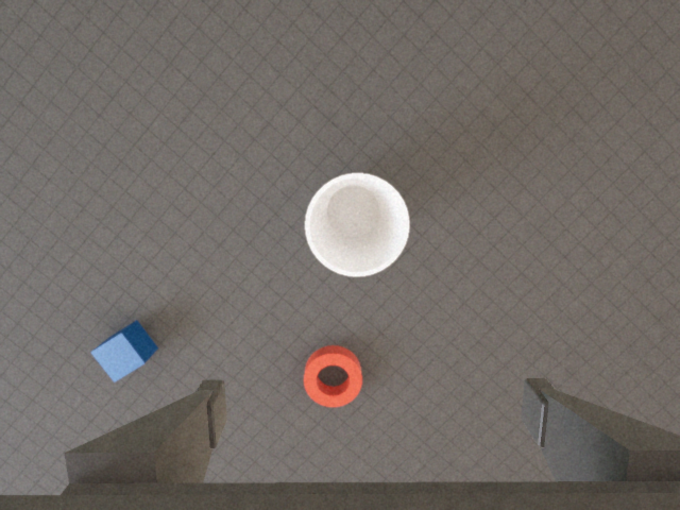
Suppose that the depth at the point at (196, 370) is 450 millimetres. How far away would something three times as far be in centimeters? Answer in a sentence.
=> Going by the figure you gave, it's 135 cm.
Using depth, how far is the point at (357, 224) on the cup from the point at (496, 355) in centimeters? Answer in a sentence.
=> The straight-line distance between the point at (357, 224) on the cup and the point at (496, 355) is 17.9 cm.
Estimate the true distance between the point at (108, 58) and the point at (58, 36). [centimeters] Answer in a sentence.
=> The segment joining the point at (108, 58) and the point at (58, 36) has a length of 4.2 cm.
